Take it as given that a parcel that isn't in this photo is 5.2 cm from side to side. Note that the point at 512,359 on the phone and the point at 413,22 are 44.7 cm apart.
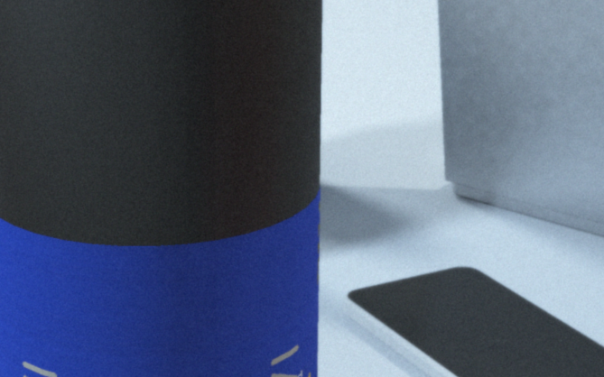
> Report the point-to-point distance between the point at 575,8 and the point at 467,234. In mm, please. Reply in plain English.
It comes to 99 millimetres.
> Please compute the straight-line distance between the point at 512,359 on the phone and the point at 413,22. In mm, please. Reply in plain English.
That's given as 447 millimetres.
